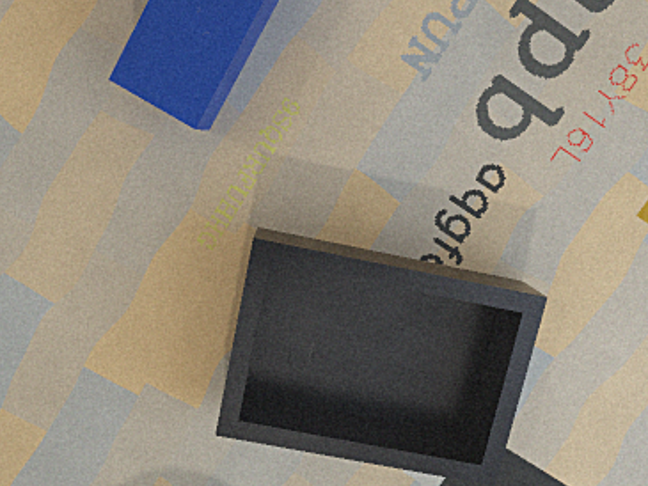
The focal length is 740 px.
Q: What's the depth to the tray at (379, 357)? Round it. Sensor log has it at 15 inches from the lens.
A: 15 inches
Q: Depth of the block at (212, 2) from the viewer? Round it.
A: about 12 inches
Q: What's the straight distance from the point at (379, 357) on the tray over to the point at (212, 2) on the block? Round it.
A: about 7 inches
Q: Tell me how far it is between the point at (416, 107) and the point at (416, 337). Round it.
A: about 5 inches
